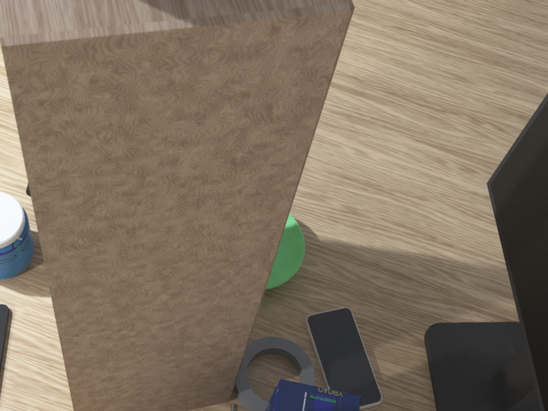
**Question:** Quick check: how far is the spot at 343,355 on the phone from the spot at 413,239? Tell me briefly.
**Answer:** ~233 mm

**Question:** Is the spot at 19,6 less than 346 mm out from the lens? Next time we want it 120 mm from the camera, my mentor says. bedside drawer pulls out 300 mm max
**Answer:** No.

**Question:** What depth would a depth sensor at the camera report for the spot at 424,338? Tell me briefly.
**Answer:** The depth is 1198 mm.

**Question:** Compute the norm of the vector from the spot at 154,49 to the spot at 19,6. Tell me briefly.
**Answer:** Approximately 76 mm.

